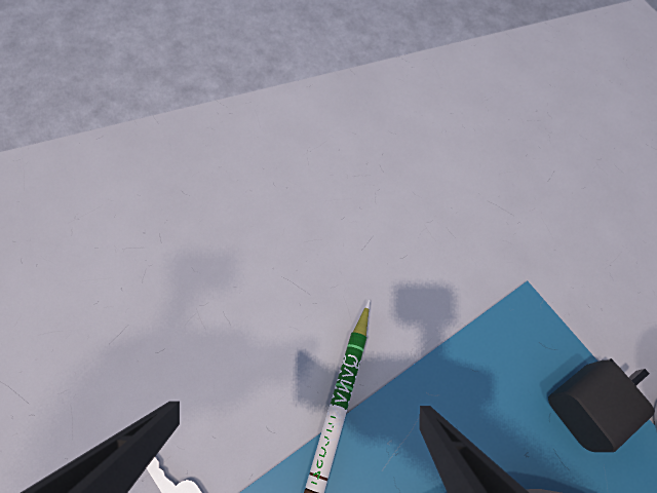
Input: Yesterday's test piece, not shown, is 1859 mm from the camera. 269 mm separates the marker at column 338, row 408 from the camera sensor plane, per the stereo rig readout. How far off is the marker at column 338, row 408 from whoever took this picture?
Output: 269 mm.
